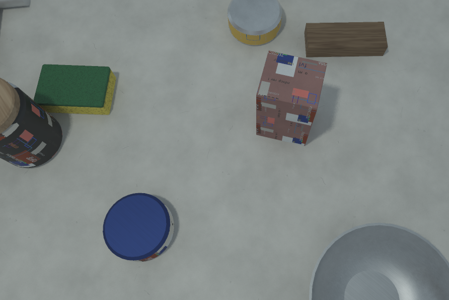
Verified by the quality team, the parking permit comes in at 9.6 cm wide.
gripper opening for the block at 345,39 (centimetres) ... 5.2
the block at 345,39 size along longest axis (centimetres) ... 12.4
